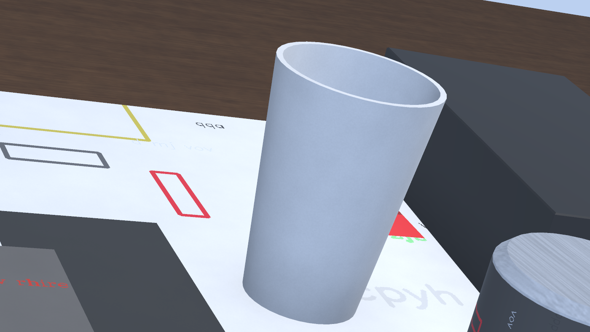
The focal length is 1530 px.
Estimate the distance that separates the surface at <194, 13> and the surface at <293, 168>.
400.4 cm

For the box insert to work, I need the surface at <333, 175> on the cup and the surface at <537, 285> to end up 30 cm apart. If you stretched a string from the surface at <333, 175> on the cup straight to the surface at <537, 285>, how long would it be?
16.8 cm

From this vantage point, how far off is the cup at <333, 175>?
67.3 cm

